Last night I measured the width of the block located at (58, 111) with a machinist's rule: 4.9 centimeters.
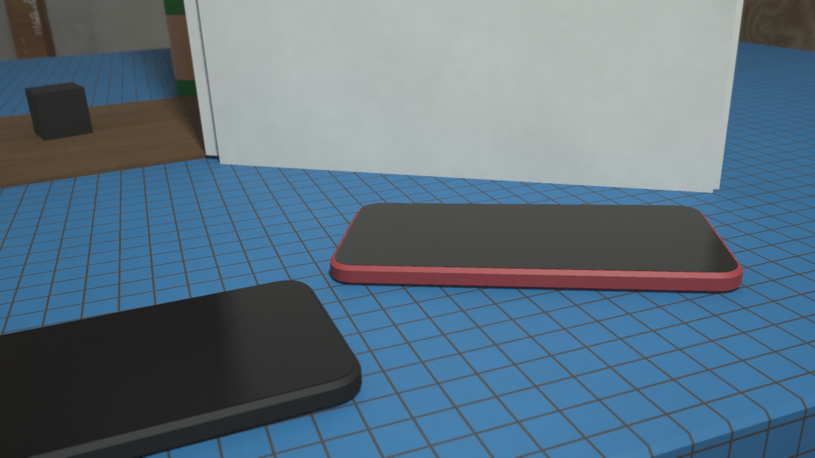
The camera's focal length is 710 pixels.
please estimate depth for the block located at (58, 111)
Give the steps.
Real size: about 4.9 cm (from the question)
Opposite edges: (31, 115), (87, 105)
Apparent size = sqrt((87 - 31)^2 + (115 - 105)^2) = 57 px
Distance = focal length * real size / apparent size = 710 * 4.9 / 57 = 61.0 cm
